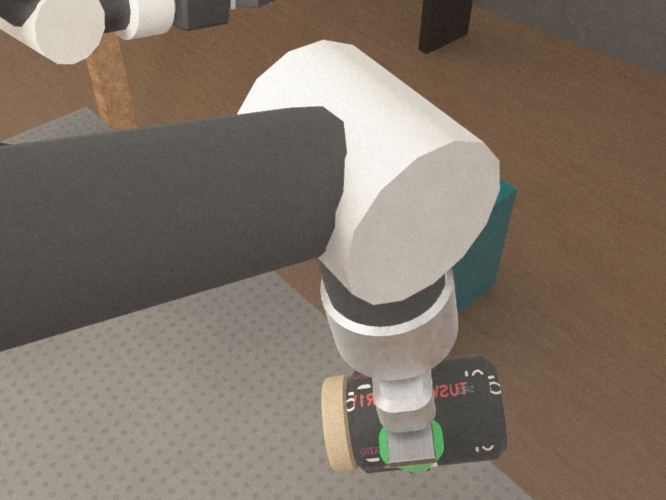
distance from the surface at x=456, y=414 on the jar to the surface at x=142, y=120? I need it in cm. 185.5
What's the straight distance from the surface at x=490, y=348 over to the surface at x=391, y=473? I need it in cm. 100.4
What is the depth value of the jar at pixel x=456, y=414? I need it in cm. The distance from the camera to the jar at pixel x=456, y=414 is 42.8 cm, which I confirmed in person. 42.8
